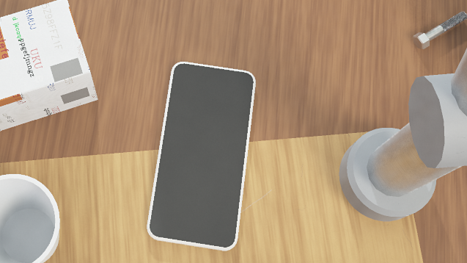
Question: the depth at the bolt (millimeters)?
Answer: Approximately 650 millimetres.

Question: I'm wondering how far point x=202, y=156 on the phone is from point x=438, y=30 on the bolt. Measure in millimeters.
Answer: Roughly 232 millimetres.

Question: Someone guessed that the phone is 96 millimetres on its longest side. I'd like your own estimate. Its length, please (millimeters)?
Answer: 147 millimetres, roughly.

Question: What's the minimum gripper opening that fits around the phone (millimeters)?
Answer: My estimate is 71 millimetres.

